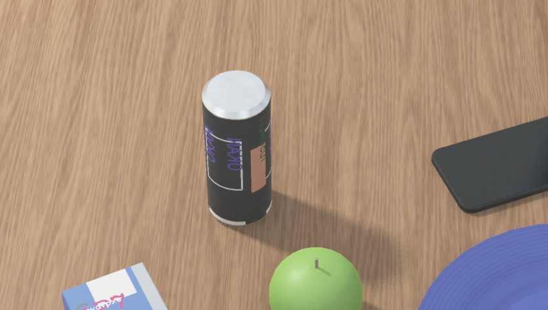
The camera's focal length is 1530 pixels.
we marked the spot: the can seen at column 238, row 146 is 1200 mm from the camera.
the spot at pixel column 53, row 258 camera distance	1255 mm
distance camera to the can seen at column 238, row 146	1200 mm
